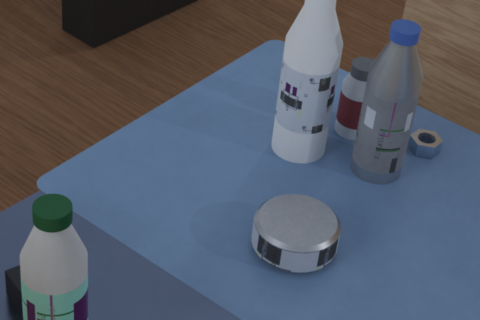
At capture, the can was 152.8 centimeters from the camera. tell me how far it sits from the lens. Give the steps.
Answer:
Depth = 152.8 cm (given)
No estimate is needed, so the answer is 152.8 cm.
